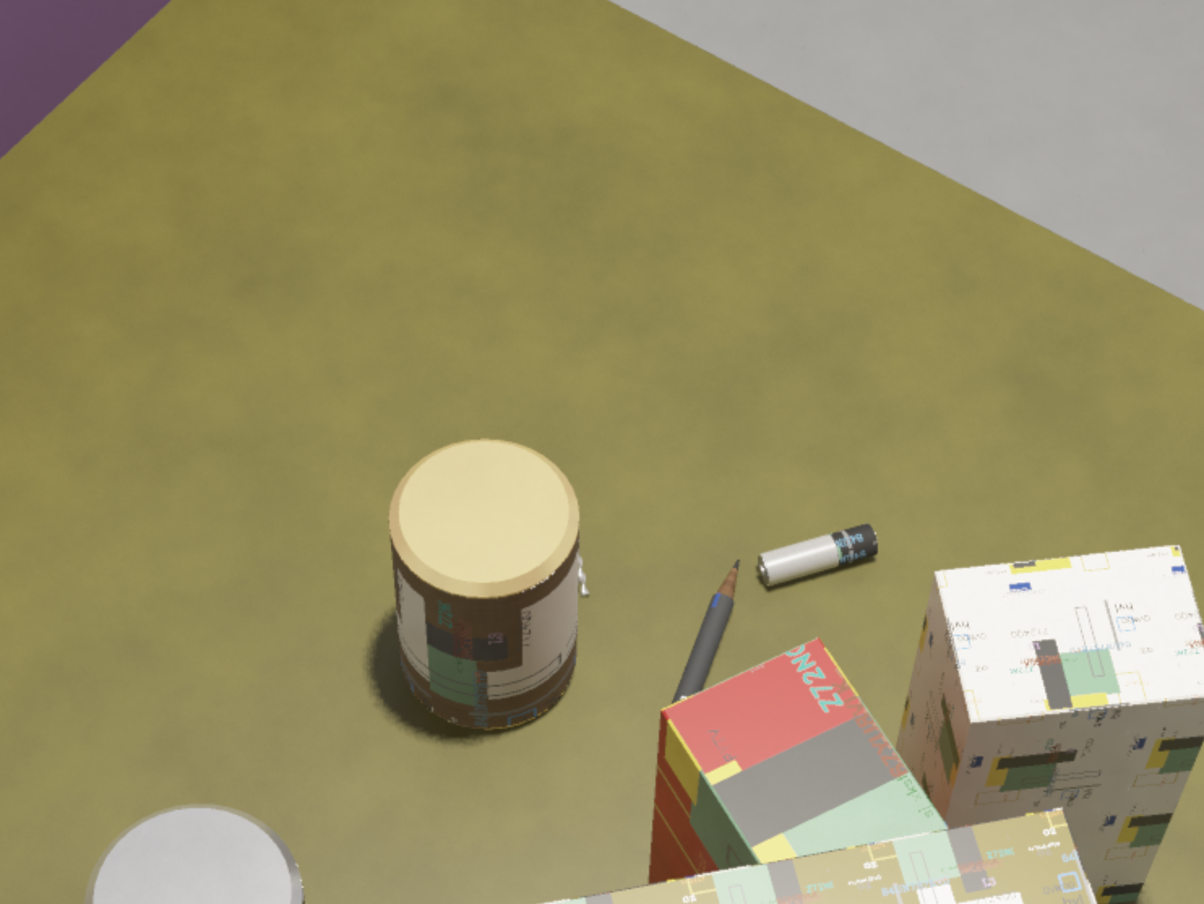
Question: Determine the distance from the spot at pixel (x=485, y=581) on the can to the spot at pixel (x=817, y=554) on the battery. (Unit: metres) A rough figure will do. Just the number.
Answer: 0.18

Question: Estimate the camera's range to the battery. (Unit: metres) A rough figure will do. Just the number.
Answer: 1.16

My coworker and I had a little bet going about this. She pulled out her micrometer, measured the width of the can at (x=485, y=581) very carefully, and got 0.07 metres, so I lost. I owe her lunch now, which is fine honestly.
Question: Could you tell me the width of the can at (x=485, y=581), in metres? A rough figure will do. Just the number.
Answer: 0.07

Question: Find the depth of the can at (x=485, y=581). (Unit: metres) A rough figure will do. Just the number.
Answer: 1.03

